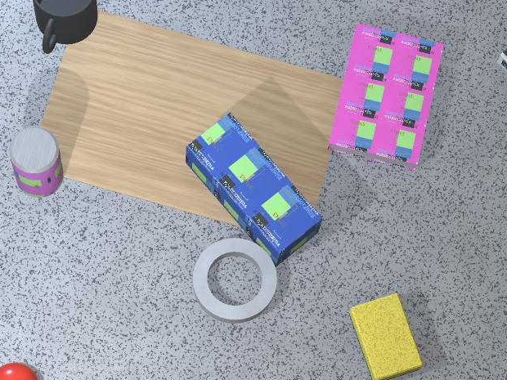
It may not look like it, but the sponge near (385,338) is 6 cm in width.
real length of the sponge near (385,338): 9 cm
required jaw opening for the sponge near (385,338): 6 cm
